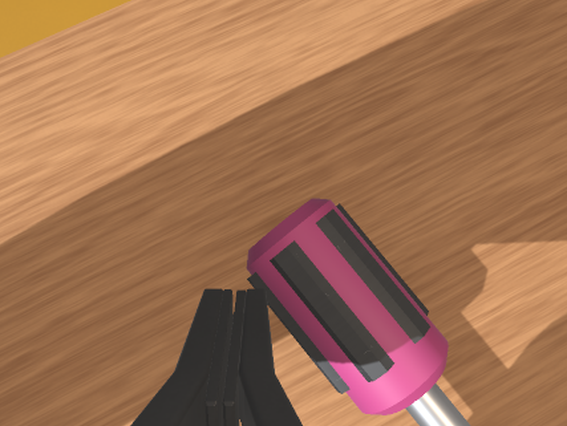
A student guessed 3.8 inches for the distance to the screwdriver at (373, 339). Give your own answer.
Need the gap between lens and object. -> The camera is separated from the screwdriver at (373, 339) by 4.6 inches.
